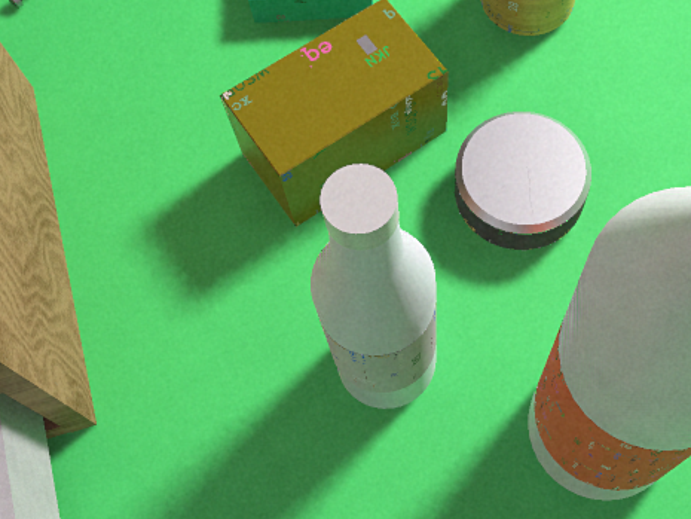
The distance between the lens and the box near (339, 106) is 22.6 inches.
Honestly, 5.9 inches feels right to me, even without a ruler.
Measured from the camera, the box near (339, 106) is 22.6 inches away.
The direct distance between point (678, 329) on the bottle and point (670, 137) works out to 13.7 inches.
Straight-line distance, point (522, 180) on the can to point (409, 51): 4.1 inches.
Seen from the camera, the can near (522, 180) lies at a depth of 23.2 inches.
